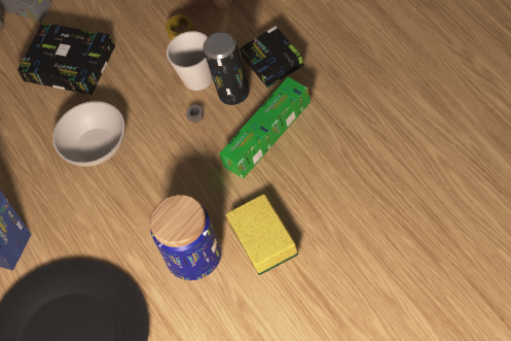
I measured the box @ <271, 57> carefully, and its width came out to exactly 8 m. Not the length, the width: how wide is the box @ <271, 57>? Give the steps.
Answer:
8 m can't be right, so I'll go by the picture.
Depth ≈ 184.4 cm
Endpoints: (252, 68), (291, 44)
Span in pixels = sqrt((291 - 252)^2 + (68 - 44)^2) = 46 px
Focal length ≈ 1110 px
Real span = depth * span in pixels / focal length = 184.4 * 46 / 1110 = 7.6 cm
